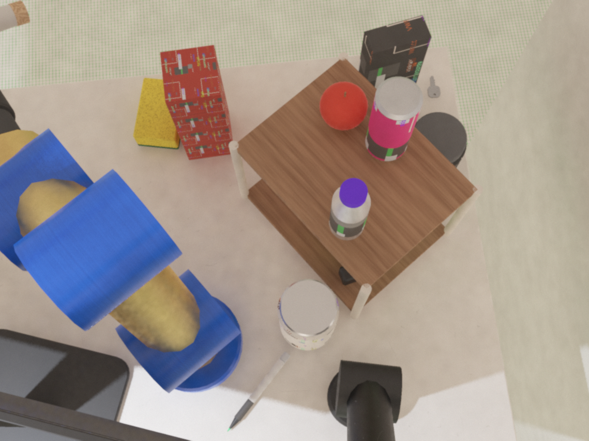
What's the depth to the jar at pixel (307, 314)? 937 millimetres
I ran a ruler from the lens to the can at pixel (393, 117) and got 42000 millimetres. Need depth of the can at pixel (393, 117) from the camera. 42000 millimetres can't be right. It looks like about 801 millimetres.
